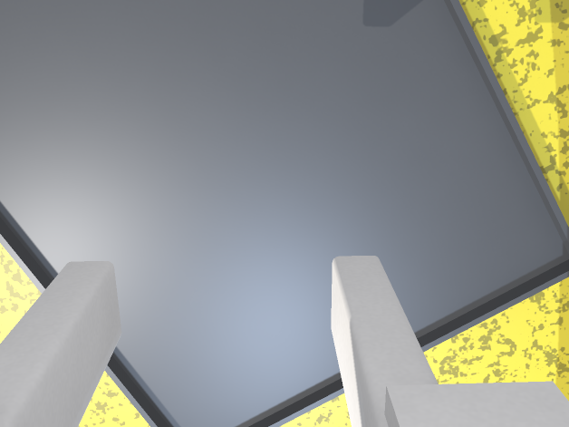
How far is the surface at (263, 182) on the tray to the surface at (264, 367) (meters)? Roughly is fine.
0.08
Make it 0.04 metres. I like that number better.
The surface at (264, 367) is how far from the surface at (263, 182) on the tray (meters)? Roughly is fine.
0.08
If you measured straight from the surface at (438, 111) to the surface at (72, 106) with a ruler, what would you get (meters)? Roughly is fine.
0.14
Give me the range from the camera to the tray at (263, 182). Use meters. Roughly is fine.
0.22
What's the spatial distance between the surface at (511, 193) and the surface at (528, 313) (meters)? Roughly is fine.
0.06
